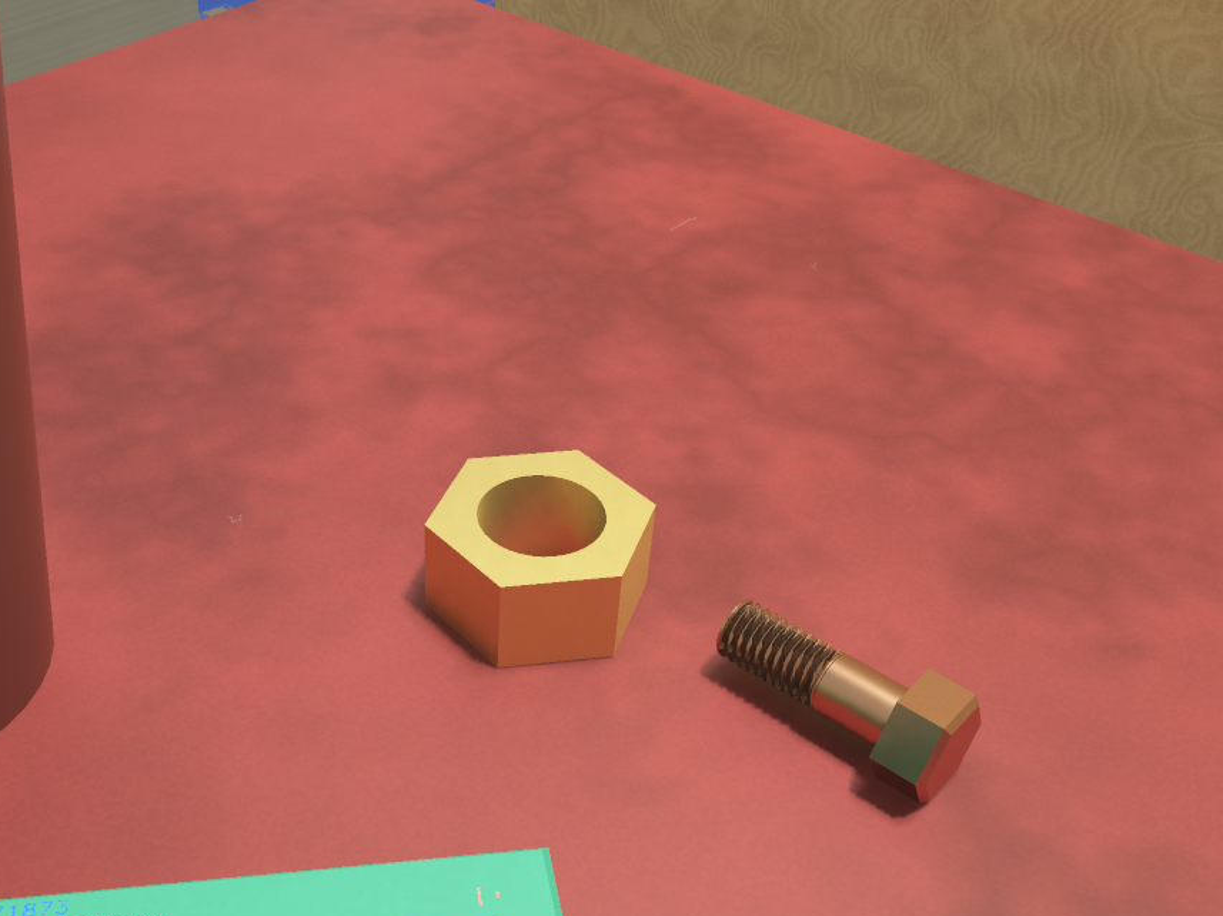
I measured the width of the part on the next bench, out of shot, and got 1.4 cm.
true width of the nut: 3.5 cm.
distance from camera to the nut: 22.2 cm.
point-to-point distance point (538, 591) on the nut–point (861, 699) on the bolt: 4.9 cm.
